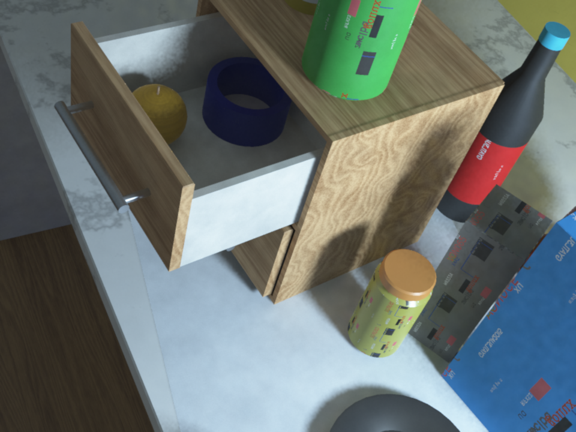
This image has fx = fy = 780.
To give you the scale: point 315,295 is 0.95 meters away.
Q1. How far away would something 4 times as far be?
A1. 3.8 meters

